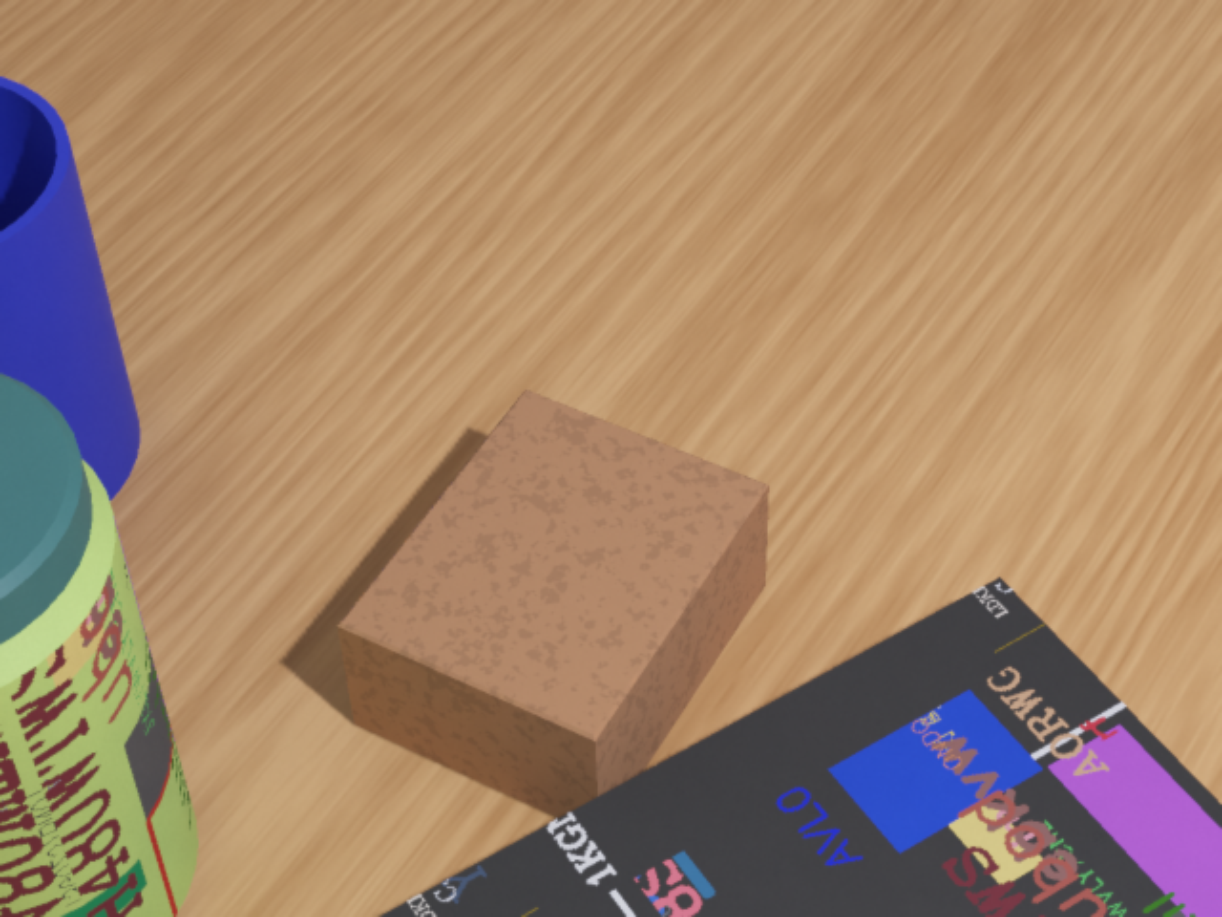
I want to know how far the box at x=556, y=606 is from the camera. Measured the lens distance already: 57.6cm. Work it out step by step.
Depth = 57.6 cm (your figure)
No estimate is needed, so the answer is 57.6 cm.
